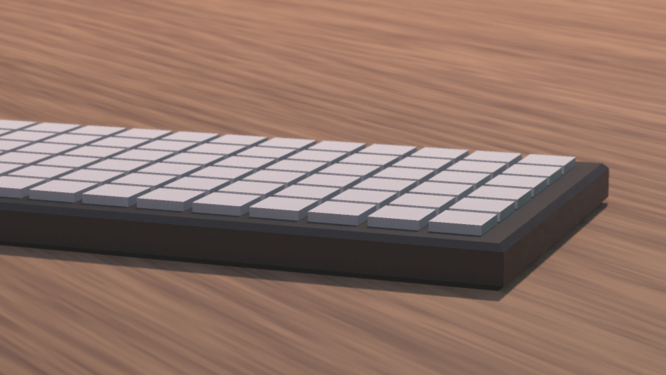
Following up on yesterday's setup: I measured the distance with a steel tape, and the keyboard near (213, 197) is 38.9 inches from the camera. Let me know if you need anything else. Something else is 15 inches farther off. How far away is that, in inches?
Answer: 53.9 inches
